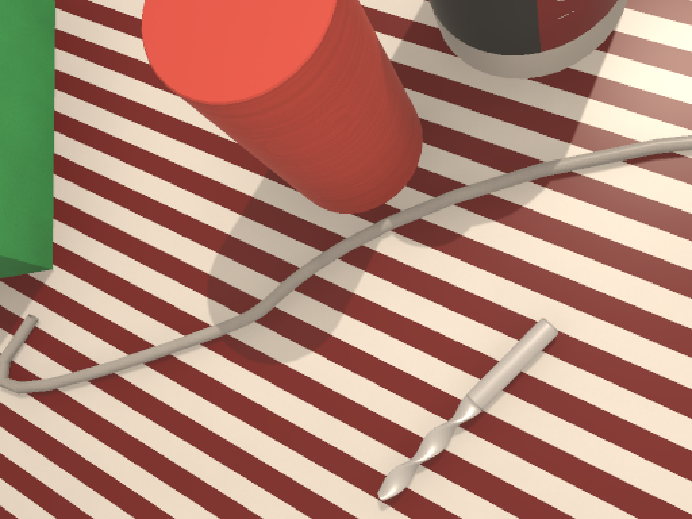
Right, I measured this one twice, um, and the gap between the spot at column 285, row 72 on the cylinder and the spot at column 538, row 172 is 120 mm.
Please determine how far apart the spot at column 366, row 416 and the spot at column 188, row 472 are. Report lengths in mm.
81
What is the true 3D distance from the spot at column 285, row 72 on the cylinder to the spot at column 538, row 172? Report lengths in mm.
120
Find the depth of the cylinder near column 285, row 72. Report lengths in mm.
179
